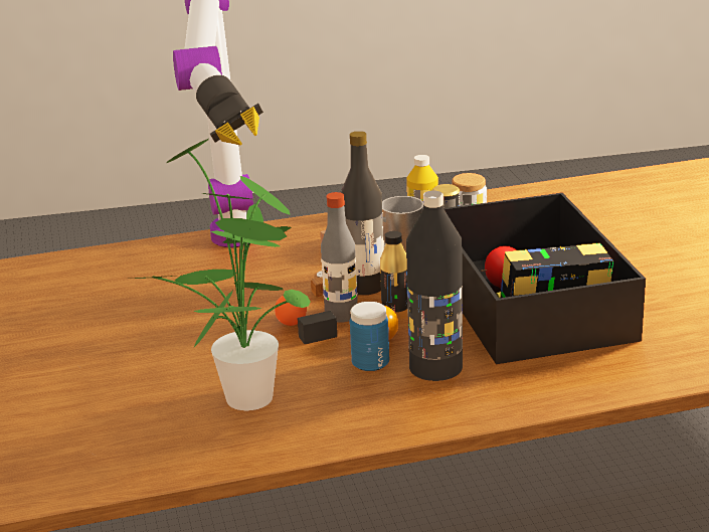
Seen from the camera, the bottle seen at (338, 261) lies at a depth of 2.26 m.
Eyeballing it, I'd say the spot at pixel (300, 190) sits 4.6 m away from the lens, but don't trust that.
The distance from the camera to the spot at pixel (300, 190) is 4.81 m.
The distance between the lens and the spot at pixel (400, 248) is 2.27 m.
